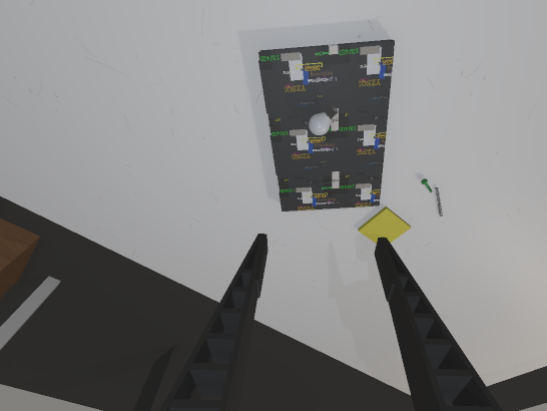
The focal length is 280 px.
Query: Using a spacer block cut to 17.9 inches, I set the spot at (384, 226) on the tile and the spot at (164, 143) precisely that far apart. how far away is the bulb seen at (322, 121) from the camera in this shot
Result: 16.3 inches
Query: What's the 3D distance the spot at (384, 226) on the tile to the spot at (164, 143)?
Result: 17.9 inches
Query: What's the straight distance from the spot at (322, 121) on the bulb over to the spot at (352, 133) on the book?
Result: 2.7 inches
